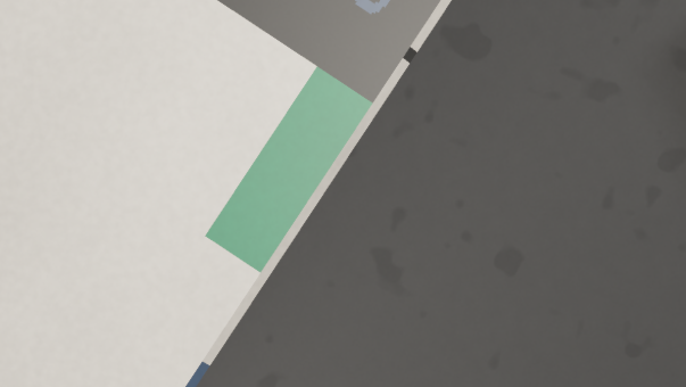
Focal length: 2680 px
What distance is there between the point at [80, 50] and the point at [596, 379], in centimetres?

30.3 cm.

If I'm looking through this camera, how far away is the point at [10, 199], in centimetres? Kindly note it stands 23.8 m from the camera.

23.8 m can't be right. It looks like about 23.8 cm.

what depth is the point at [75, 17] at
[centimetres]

23.9 cm.

